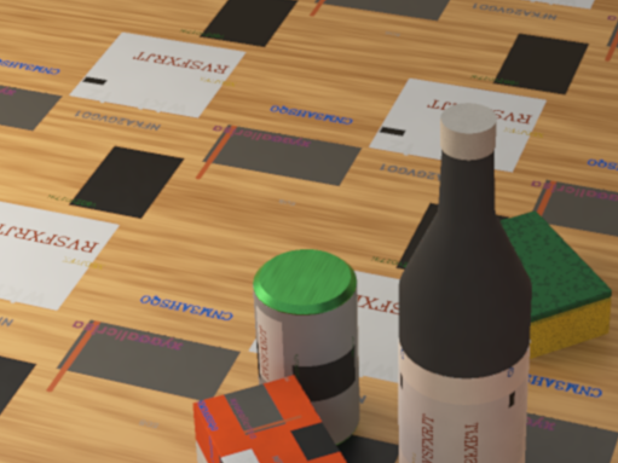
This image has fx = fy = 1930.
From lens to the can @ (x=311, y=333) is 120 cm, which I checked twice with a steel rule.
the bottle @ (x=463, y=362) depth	108 cm.
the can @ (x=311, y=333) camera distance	120 cm.
